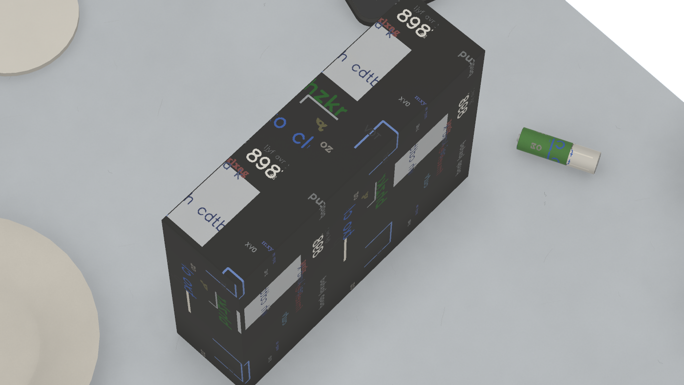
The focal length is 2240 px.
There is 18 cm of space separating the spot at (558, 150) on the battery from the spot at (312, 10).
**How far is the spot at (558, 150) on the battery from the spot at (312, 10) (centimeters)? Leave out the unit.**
18

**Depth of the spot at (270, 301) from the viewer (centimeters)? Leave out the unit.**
119.5

